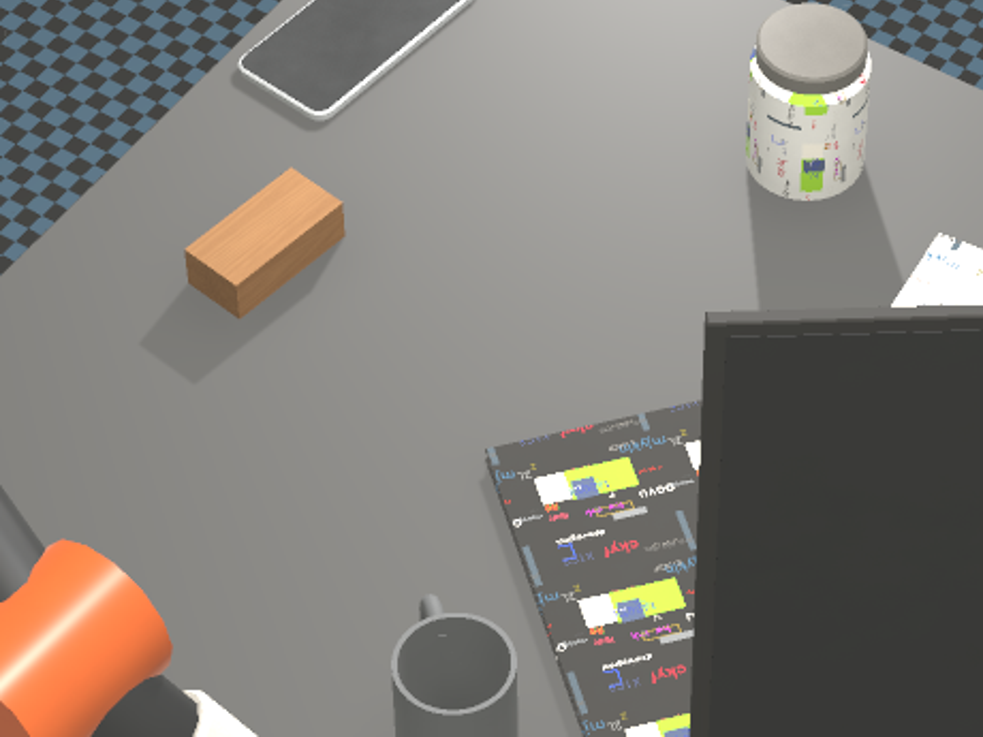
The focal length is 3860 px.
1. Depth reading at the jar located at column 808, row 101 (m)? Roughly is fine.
2.3 meters.
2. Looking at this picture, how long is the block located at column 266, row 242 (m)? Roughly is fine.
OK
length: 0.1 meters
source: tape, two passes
0.1 meters.
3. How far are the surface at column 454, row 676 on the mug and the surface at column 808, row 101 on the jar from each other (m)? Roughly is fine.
0.5 meters.
